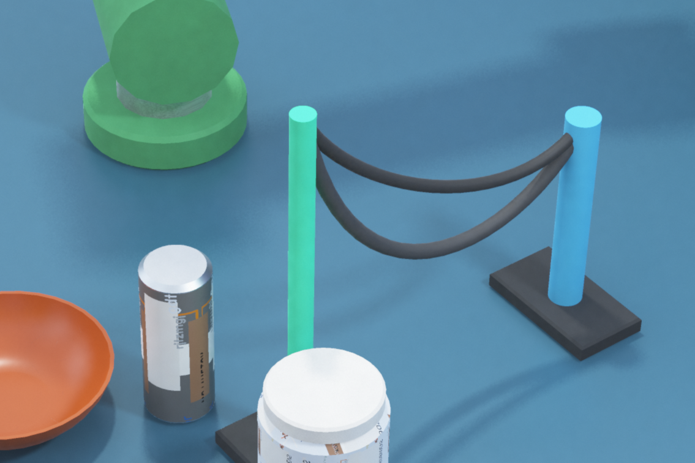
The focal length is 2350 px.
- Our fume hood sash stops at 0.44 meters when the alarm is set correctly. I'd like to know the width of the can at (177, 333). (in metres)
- 0.05 meters
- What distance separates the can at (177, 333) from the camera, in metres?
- 1.68 meters
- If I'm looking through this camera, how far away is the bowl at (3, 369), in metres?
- 1.78 meters
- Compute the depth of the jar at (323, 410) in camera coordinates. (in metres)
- 1.56 meters
